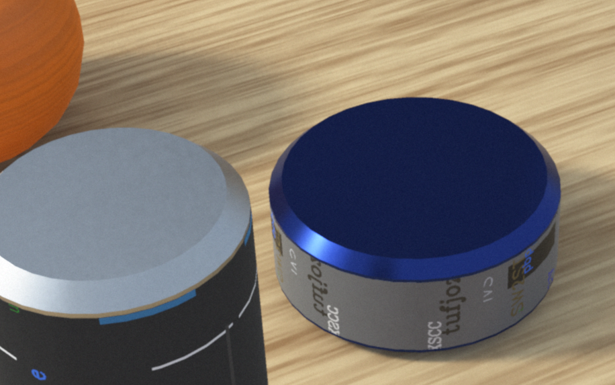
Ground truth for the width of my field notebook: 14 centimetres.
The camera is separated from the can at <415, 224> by 43 centimetres.
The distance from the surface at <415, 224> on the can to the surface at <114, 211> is 16 centimetres.
